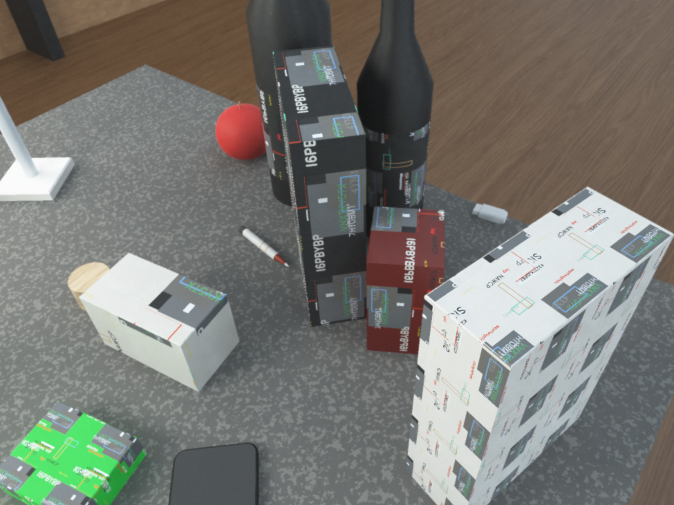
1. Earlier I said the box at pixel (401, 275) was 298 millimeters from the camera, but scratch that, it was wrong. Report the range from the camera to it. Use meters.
0.47
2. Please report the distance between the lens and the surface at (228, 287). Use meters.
0.621
